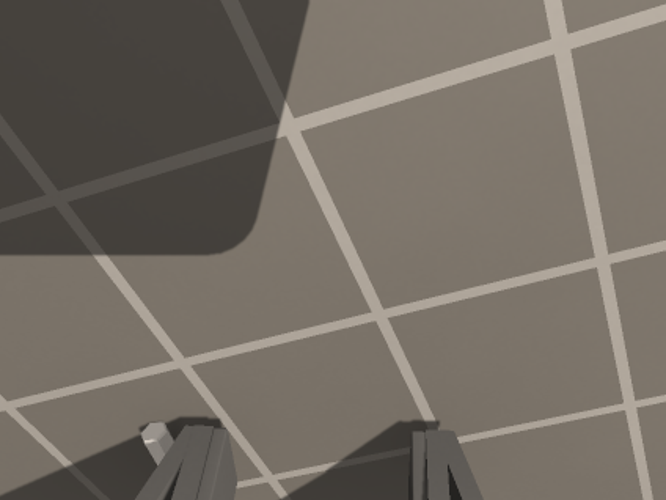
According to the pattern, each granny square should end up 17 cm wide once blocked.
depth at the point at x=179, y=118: 8 cm.
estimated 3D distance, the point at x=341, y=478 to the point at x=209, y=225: 6 cm.
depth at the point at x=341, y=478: 13 cm.
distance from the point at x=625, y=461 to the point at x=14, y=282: 10 cm.
